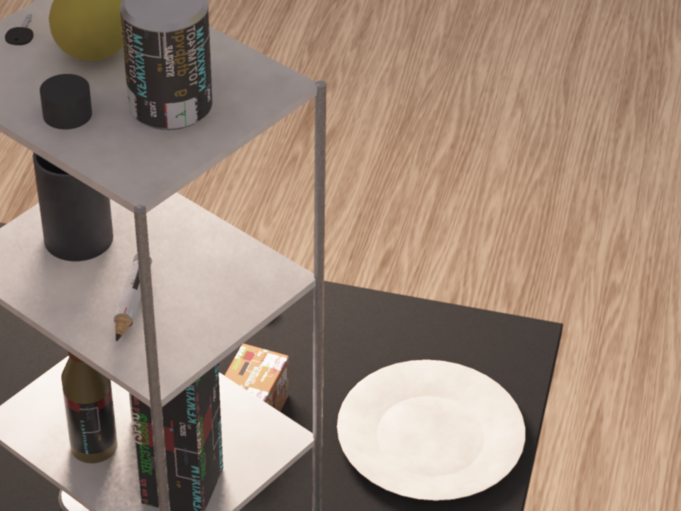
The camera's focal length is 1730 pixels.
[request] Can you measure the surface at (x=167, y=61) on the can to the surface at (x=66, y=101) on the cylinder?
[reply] Just about 0.1 meters.
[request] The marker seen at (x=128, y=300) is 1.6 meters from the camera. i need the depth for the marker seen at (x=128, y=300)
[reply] 1.6 meters.
